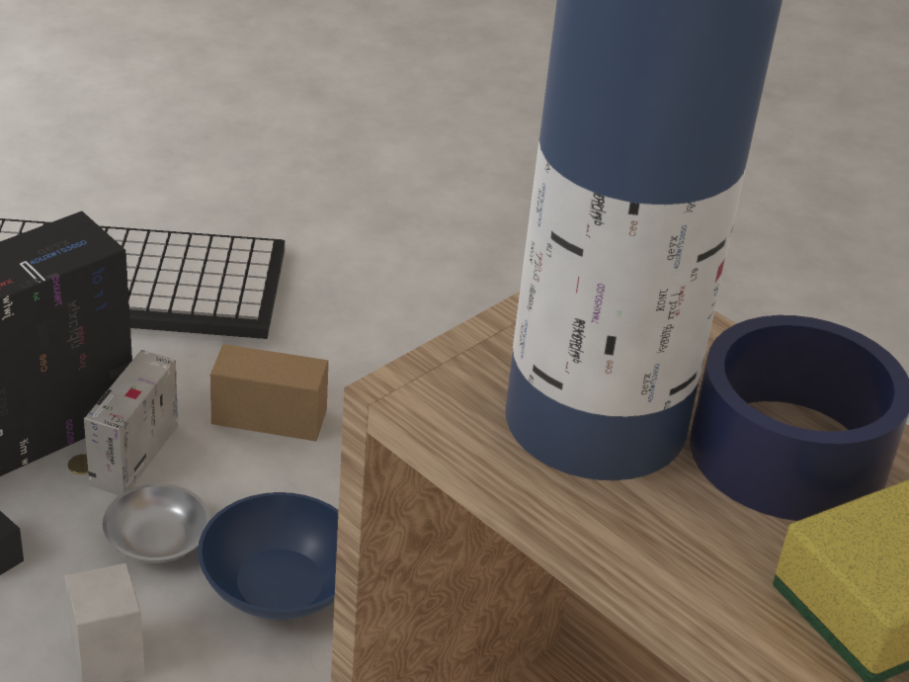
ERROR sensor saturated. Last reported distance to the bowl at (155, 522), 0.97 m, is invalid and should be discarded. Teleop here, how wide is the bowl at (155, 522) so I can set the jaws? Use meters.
0.07 m
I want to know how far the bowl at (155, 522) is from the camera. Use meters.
1.2 m
